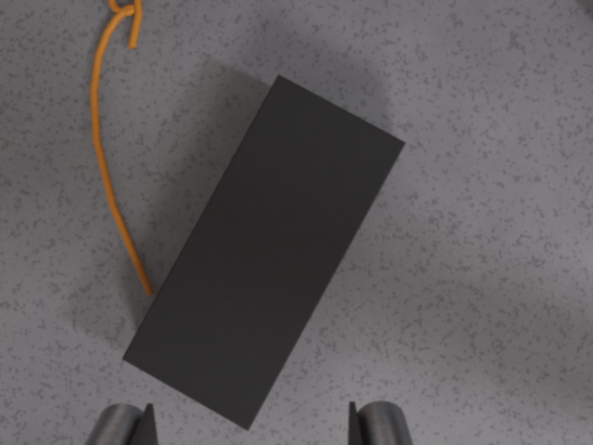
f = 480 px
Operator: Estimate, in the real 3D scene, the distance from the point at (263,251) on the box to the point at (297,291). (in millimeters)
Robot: 21 mm
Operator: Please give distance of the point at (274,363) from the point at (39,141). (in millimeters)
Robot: 144 mm
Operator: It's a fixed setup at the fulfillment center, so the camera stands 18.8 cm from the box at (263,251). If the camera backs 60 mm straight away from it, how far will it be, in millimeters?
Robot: 248 mm
